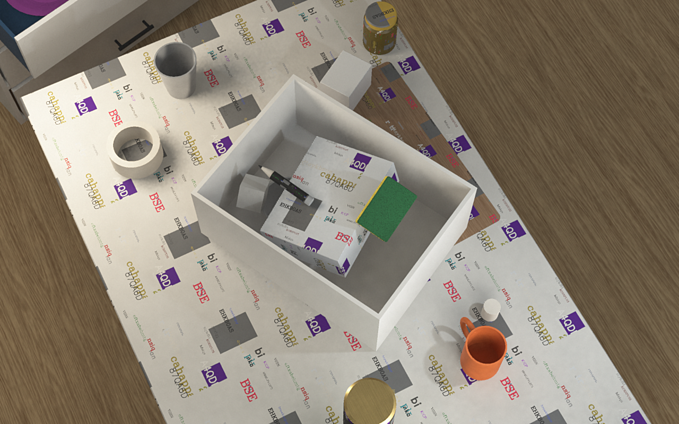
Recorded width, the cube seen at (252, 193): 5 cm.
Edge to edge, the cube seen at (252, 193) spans 5 cm.
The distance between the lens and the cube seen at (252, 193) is 196 cm.
